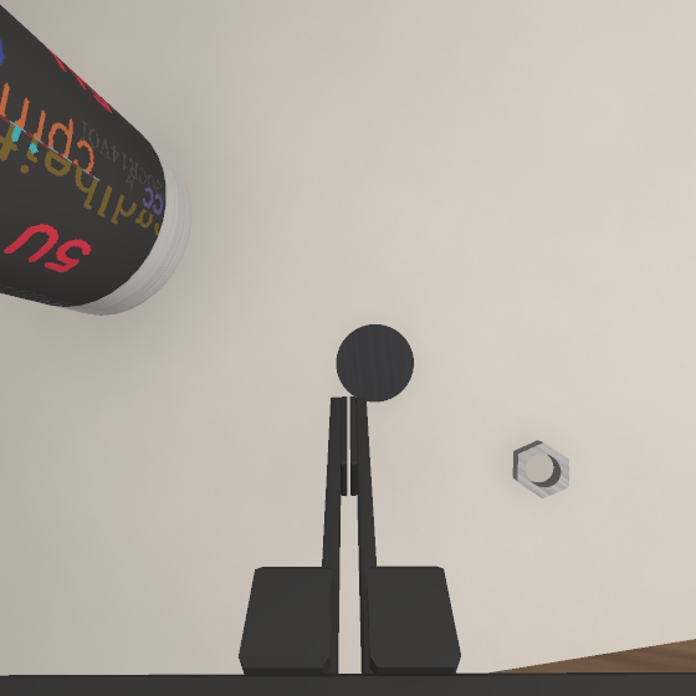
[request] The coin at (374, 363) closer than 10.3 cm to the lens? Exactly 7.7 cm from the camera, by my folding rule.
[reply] Yes
